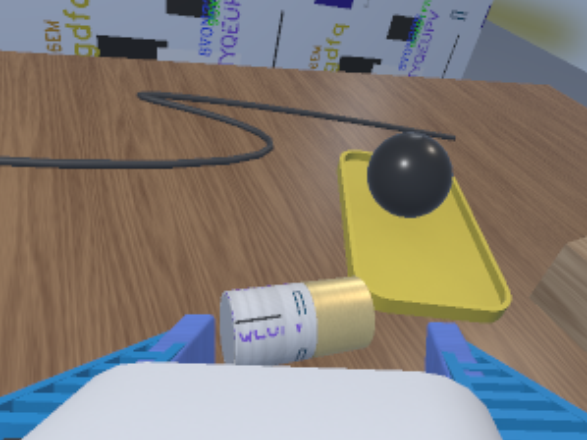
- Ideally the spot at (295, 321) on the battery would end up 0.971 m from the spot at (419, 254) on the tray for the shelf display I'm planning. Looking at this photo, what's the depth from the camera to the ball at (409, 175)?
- About 0.266 m
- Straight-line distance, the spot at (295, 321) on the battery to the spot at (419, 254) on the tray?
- About 0.119 m
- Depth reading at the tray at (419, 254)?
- About 0.276 m
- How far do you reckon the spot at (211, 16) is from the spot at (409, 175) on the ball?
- About 0.457 m
